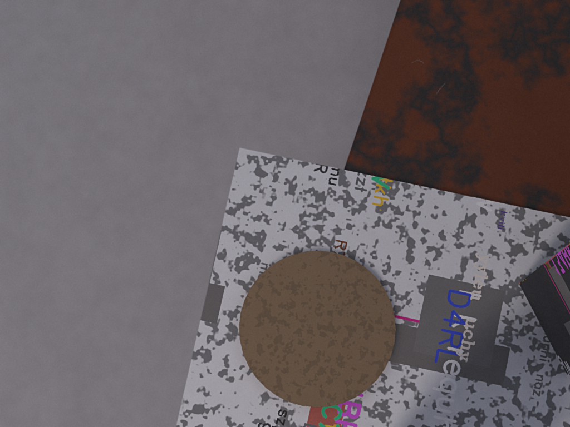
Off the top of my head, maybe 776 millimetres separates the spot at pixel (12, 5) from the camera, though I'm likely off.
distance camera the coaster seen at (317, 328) 822 millimetres
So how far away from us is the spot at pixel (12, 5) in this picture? 1579 millimetres
